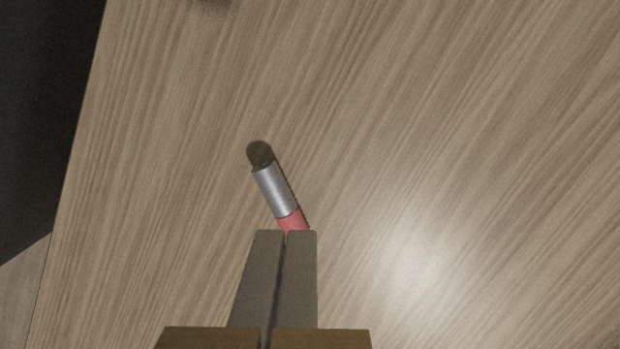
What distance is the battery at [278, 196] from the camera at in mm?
221 mm

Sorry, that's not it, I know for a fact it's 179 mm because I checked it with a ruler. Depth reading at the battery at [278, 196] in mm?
179 mm

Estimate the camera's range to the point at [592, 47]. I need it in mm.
164 mm

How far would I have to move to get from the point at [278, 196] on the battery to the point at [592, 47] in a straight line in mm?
174 mm

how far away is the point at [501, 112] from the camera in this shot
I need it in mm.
176 mm

